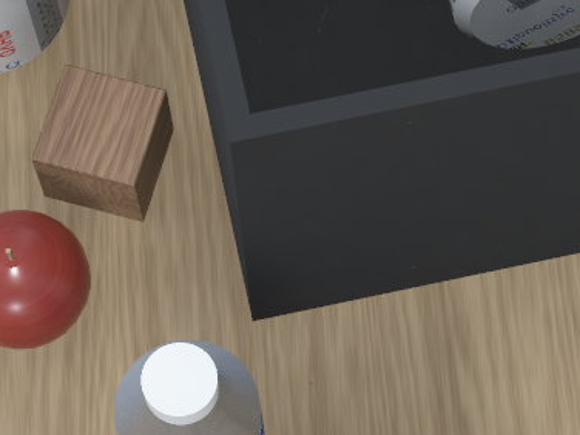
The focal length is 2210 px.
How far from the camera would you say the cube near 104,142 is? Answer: about 39.7 inches
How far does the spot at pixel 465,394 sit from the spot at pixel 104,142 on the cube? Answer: about 7.9 inches
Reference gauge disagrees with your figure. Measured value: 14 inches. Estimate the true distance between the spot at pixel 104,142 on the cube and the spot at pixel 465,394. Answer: 14 inches
